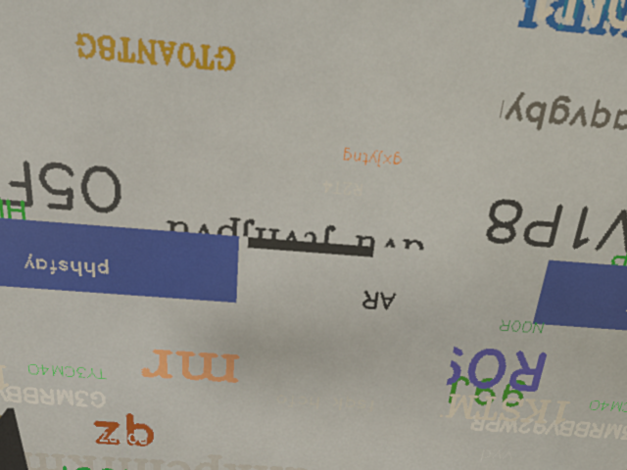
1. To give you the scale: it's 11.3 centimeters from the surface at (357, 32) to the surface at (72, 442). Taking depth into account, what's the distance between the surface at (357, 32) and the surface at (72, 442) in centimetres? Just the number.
11.3
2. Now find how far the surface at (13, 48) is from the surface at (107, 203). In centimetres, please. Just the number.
3.2
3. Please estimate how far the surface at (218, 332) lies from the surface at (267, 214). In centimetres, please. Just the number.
3
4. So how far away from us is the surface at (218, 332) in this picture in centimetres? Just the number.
13.6
